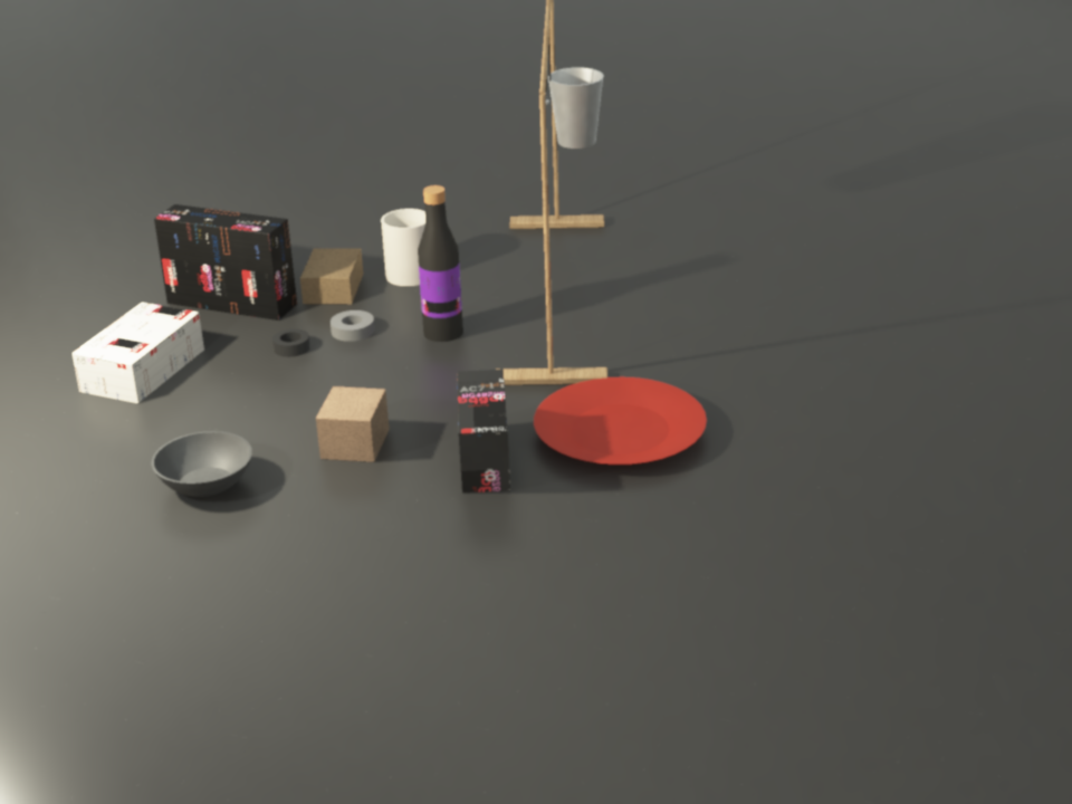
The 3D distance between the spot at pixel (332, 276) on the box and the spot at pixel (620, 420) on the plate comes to 1.9ft.
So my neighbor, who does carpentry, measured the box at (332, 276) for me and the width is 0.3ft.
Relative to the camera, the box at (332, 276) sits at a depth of 7.9ft.
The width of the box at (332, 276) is 0.3ft.
